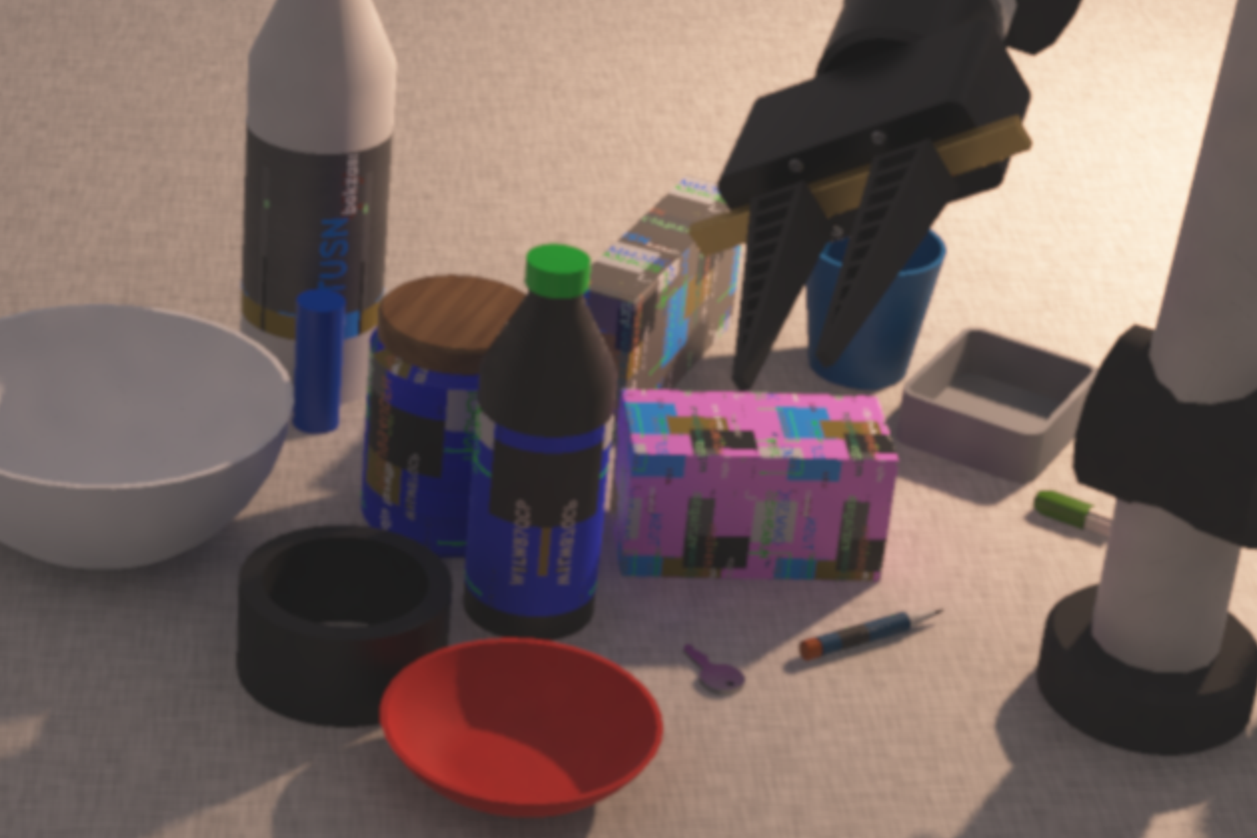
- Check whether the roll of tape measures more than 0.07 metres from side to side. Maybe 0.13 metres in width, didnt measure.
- Yes
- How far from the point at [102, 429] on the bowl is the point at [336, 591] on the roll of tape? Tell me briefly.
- The distance is about 0.19 metres.
